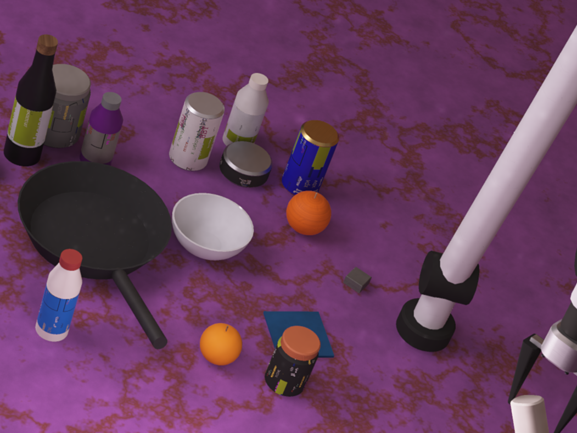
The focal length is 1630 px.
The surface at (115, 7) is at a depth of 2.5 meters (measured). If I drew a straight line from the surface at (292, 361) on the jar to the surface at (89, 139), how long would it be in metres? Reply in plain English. Straight line: 0.45 meters.
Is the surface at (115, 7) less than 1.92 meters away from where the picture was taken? no
